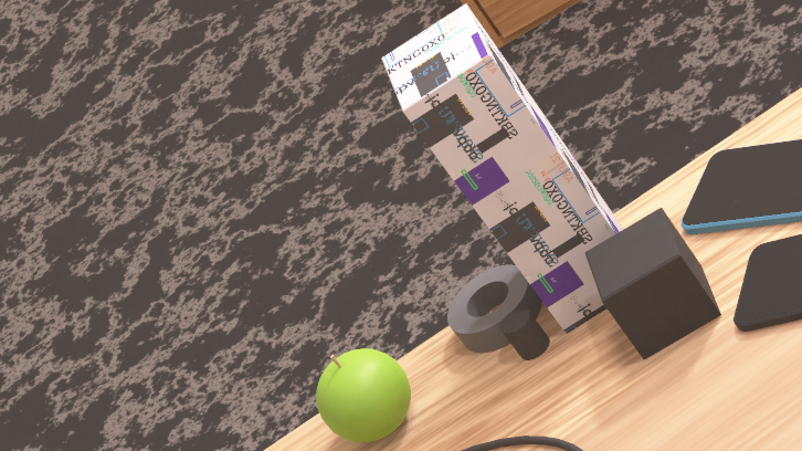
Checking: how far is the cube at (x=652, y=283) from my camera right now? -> 1.96 m
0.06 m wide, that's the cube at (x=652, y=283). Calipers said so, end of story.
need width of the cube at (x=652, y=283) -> 0.06 m
